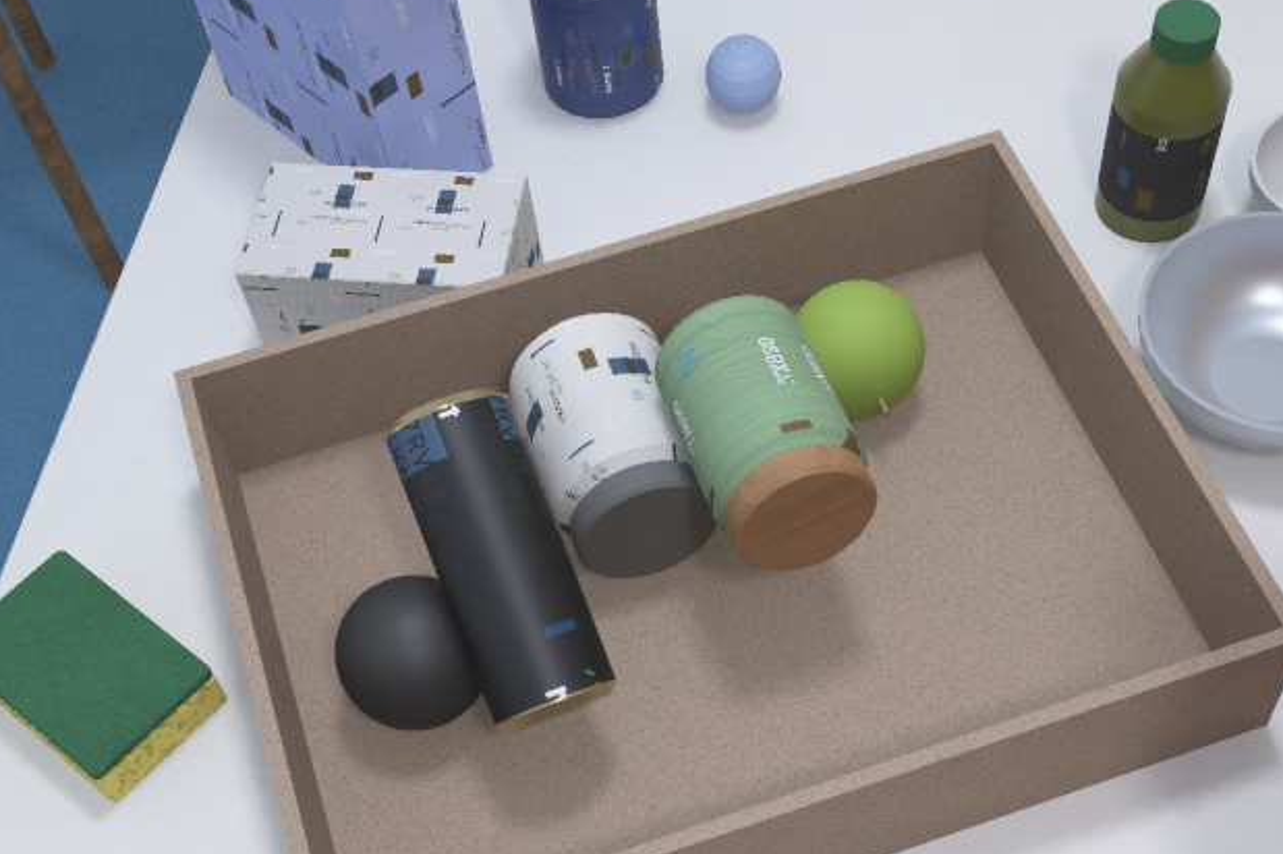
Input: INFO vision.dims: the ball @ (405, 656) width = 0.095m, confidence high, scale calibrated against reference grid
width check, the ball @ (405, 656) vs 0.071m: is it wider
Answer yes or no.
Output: yes
